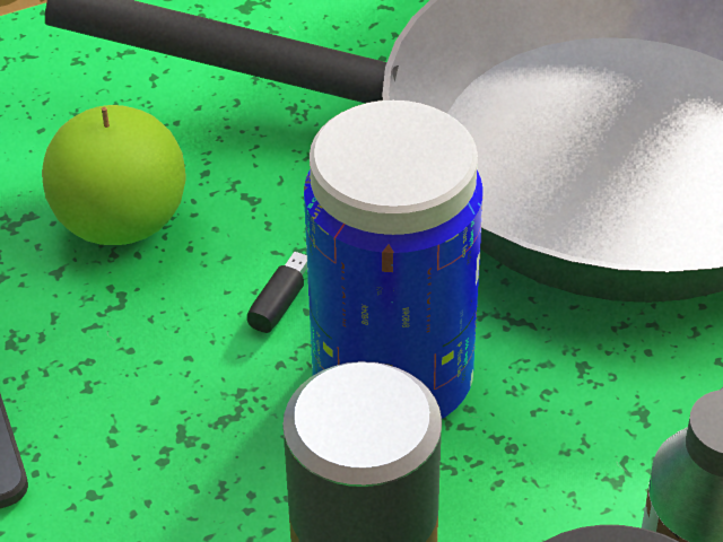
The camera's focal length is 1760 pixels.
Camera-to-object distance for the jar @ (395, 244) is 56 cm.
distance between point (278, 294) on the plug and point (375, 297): 10 cm
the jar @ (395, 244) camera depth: 56 cm
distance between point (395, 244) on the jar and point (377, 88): 17 cm
